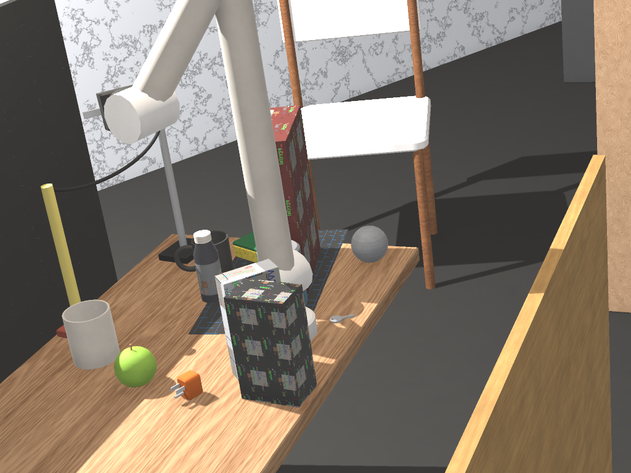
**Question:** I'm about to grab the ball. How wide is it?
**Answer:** around 7 centimetres

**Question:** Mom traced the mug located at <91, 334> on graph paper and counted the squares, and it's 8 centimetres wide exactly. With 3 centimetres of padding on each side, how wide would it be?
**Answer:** 14 centimetres

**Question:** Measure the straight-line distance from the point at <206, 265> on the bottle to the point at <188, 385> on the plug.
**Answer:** around 34 centimetres

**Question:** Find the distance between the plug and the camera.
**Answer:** around 174 centimetres

